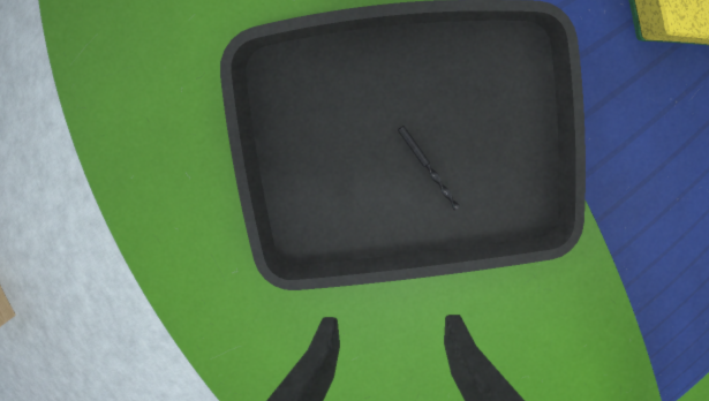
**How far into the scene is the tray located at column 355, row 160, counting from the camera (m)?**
0.207 m

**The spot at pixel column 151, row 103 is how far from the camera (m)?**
0.211 m

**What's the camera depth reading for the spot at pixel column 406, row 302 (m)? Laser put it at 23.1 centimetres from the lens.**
0.231 m

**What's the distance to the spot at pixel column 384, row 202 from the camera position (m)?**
0.213 m

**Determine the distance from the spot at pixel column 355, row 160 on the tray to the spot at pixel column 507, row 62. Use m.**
0.106 m

